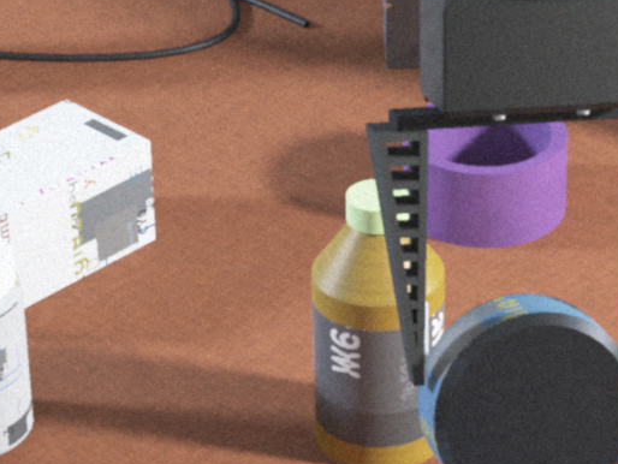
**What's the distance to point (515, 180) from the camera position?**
1586 mm

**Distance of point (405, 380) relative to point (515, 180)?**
219 mm

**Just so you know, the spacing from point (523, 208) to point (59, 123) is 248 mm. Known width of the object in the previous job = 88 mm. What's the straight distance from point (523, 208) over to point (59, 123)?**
248 mm

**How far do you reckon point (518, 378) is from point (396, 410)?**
263 mm

